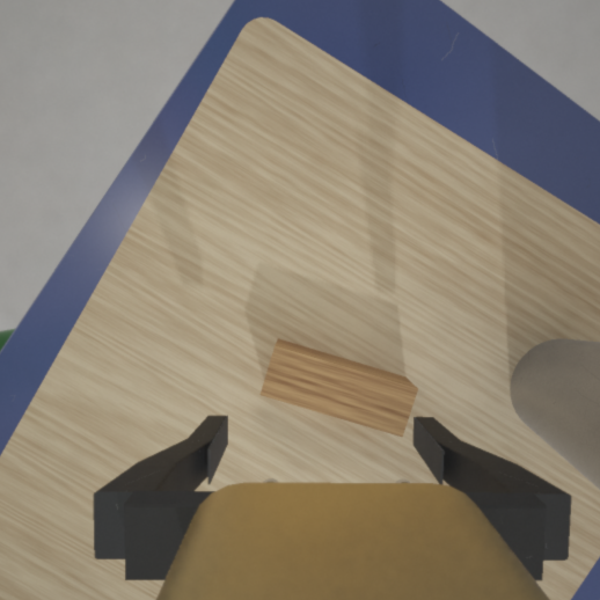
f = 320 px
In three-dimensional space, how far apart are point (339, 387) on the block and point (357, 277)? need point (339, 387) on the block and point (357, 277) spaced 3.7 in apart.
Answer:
Close to 2.3 in.
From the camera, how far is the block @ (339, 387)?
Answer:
About 6.3 in from the camera.
